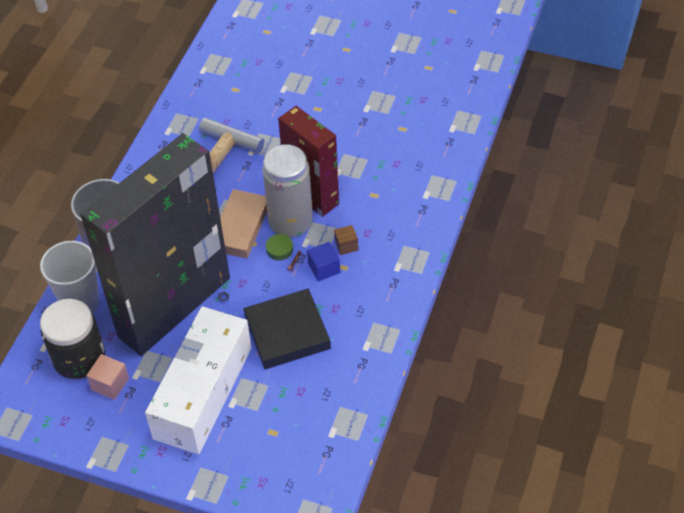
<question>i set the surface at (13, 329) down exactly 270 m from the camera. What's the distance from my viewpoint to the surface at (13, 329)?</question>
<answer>It looks closer to 273 centimetres, so I'd double-check that 270 m.</answer>
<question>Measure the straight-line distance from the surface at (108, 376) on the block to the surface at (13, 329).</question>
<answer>101 centimetres.</answer>
